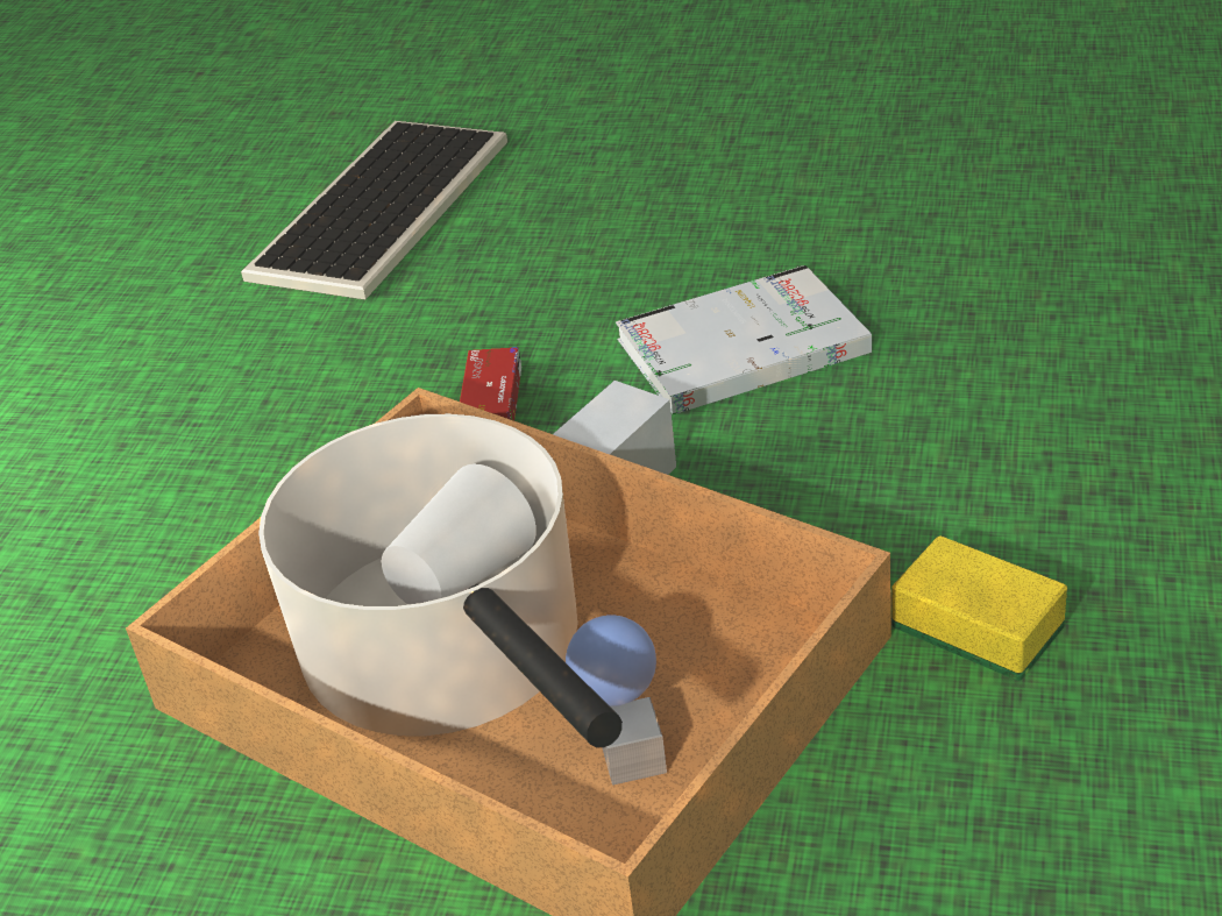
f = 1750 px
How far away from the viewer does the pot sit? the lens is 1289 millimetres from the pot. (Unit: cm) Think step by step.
Distance from the camera: about 128.9 cm, as given
So the depth is 128.9 cm.
